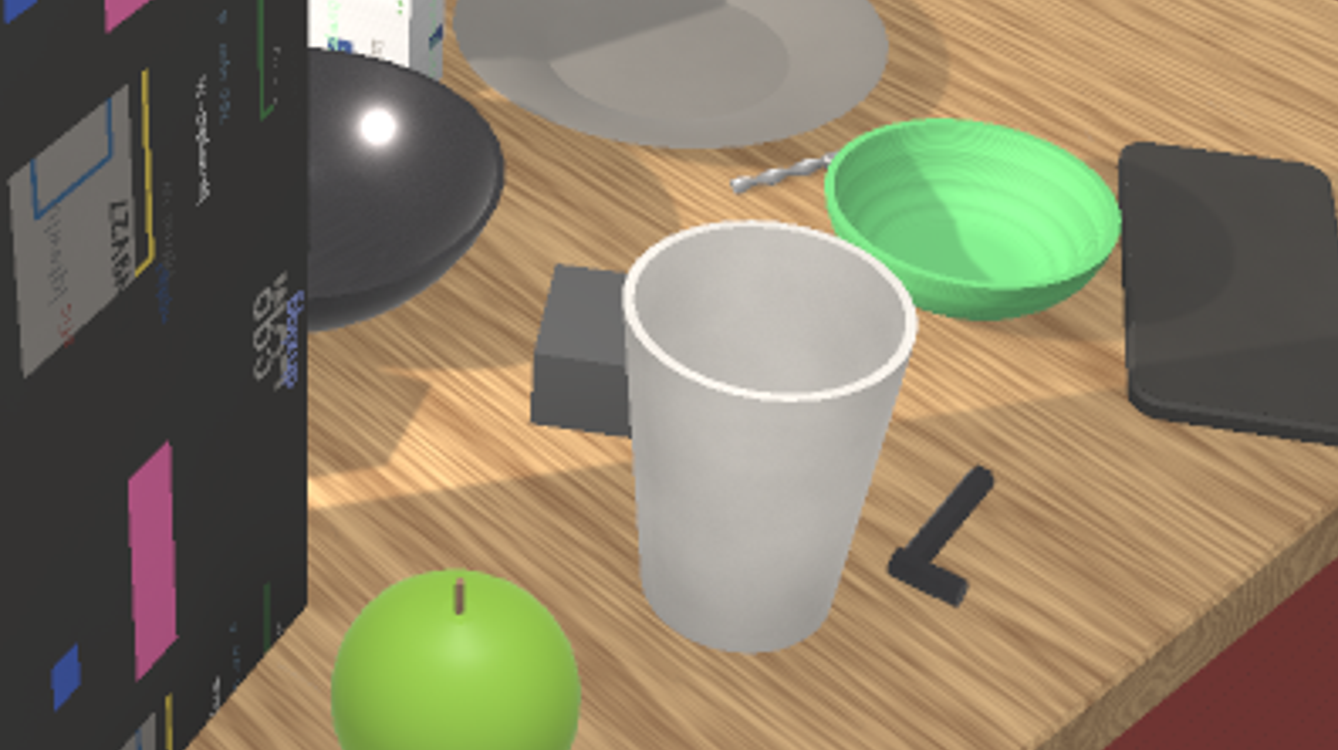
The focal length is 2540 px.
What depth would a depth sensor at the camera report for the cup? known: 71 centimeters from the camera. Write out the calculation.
Distance from the camera = 71.0 cm (from the question)
So the depth is 71.0 cm.
